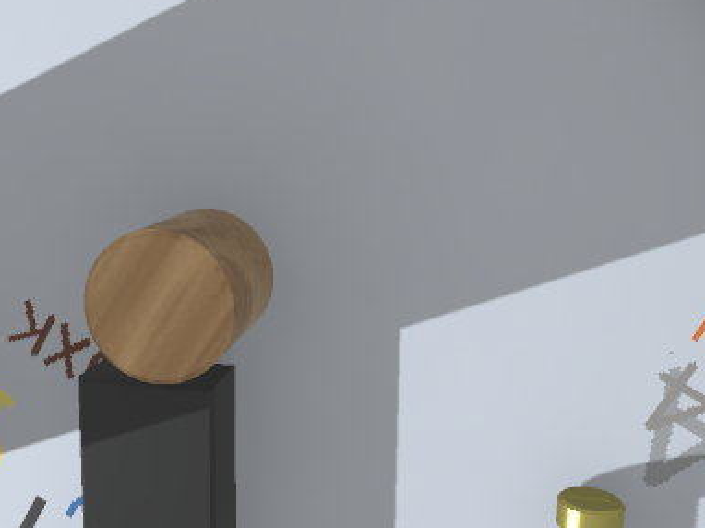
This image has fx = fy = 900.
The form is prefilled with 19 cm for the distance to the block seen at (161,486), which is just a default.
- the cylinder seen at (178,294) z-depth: 14 cm
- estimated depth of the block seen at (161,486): 17 cm
